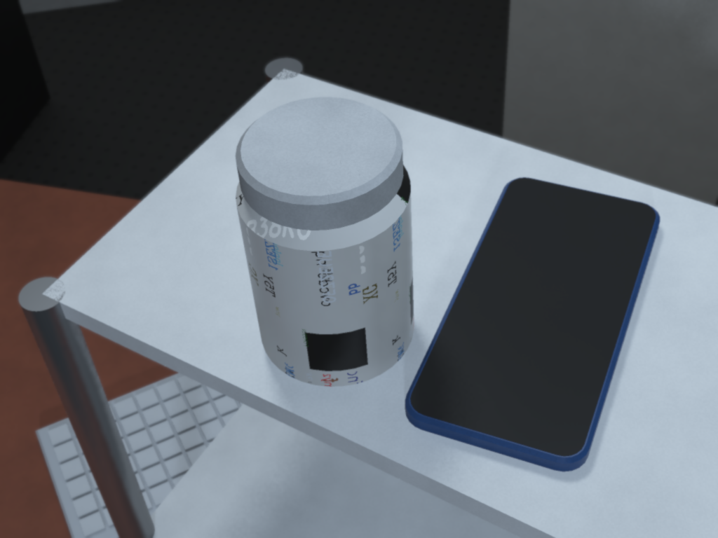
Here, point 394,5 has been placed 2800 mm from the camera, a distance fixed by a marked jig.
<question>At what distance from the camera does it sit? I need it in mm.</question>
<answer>2800 mm.</answer>
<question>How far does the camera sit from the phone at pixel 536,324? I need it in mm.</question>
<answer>400 mm.</answer>
